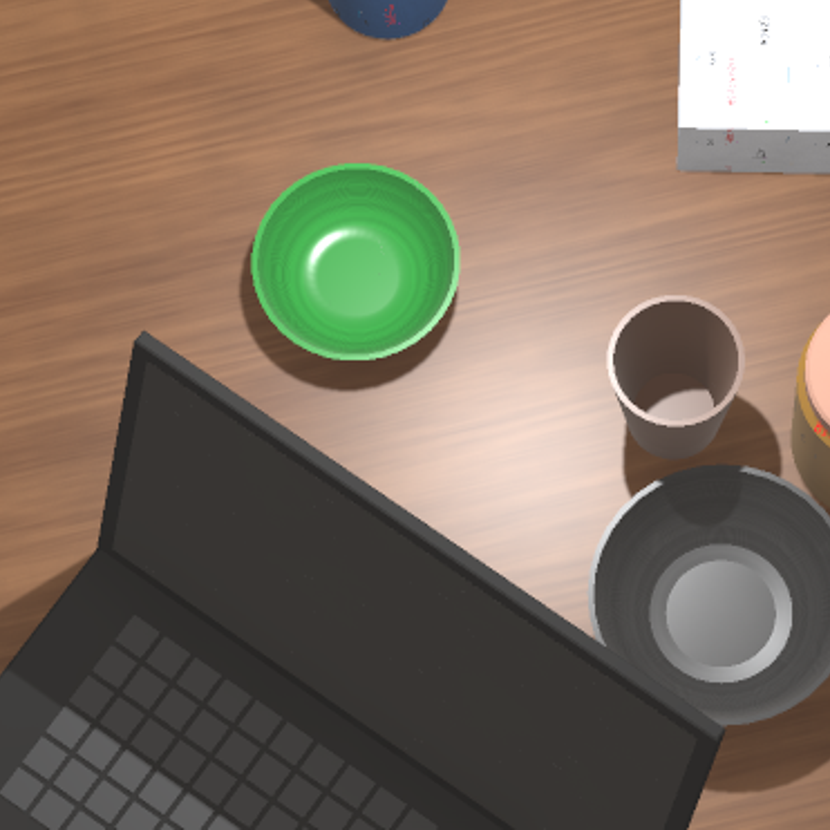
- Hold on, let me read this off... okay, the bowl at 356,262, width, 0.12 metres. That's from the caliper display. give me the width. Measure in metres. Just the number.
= 0.12
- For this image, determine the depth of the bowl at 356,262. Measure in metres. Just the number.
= 3.44
